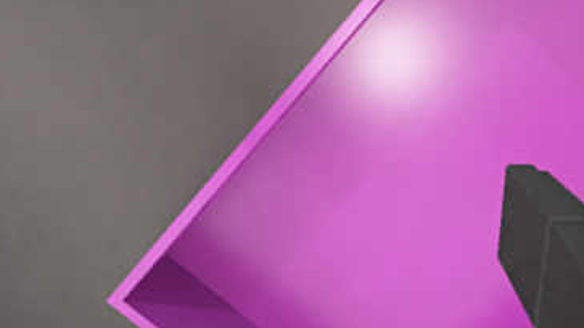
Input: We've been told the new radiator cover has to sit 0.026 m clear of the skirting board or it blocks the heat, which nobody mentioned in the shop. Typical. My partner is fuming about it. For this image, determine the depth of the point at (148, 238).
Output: I'd estimate 0.207 m.
